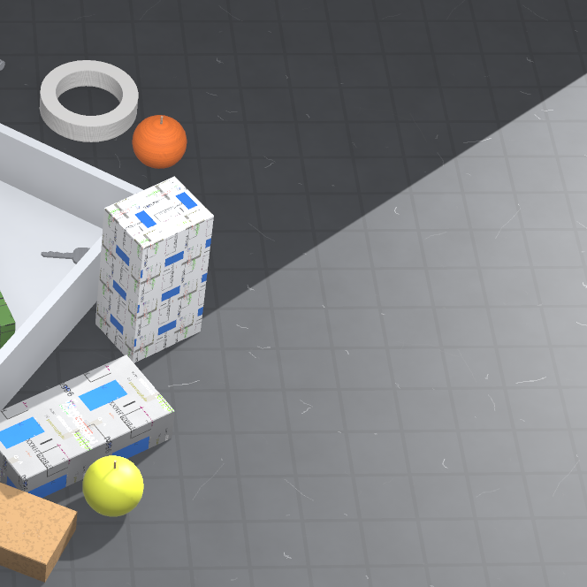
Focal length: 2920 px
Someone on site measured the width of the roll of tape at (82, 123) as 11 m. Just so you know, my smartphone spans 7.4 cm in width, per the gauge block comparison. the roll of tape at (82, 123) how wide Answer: That 11 m doesn't fit this picture. I'd estimate 11 cm.
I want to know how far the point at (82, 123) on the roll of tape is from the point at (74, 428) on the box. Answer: 47 cm
